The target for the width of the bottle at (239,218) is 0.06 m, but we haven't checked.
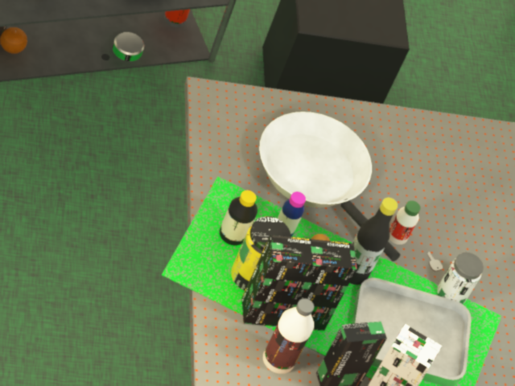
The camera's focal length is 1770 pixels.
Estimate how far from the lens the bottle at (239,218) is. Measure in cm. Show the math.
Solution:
Real size ≈ 5.5 cm
Edge pixels: (227, 212), (253, 223)
Size in the image = √((253 − 227)² + (223 − 212)²) = 28 px
Distance from the camera = focal length × real size ÷ size in the image = 1770 × 5.5 ÷ 28 = 347.7 cm
